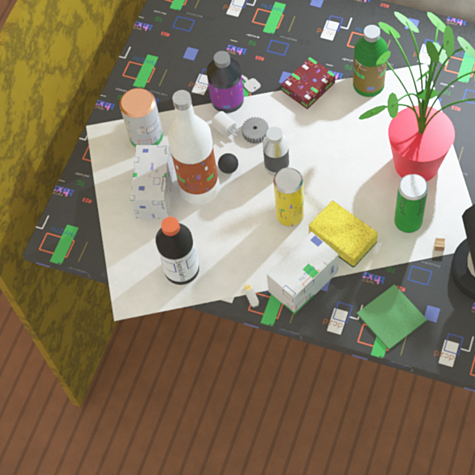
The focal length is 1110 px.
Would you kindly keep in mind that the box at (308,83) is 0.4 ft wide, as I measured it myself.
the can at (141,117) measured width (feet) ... 0.3
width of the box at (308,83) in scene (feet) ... 0.4
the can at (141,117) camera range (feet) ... 8.9
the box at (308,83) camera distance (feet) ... 9.5
